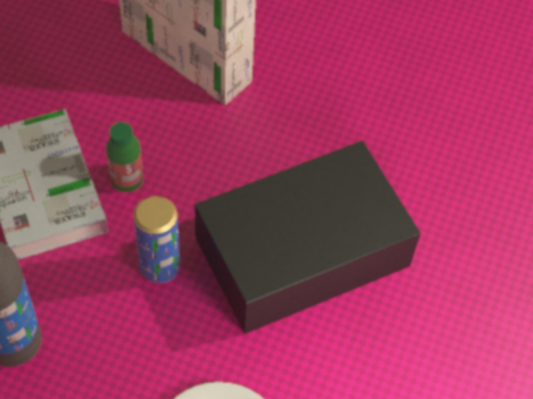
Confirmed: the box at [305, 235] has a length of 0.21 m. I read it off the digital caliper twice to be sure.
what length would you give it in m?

0.21 m, going by the figure you gave.

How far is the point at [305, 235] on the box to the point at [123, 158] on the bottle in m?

Straight line: 0.22 m.

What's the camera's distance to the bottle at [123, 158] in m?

It's 1.17 m away.

